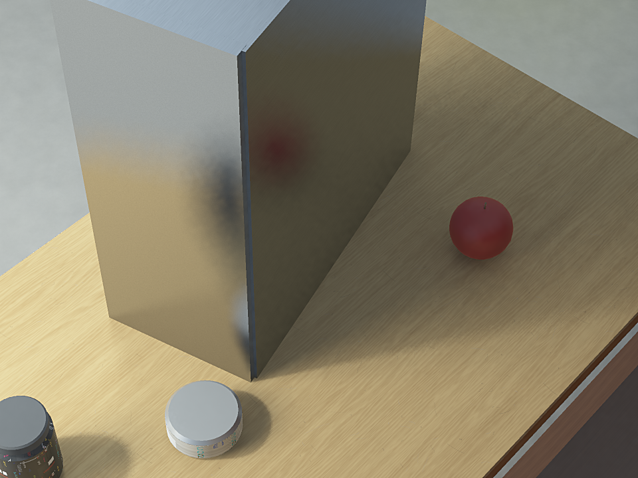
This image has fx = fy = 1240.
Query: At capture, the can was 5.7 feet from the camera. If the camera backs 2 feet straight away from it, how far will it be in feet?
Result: 7.7 feet.
